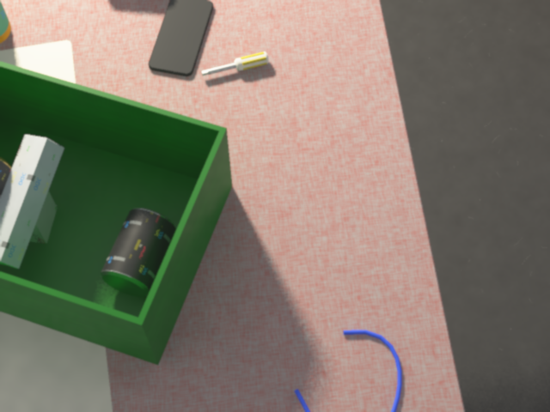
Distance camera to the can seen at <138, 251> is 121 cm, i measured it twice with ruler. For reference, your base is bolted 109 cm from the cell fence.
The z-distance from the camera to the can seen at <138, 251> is 121 cm.
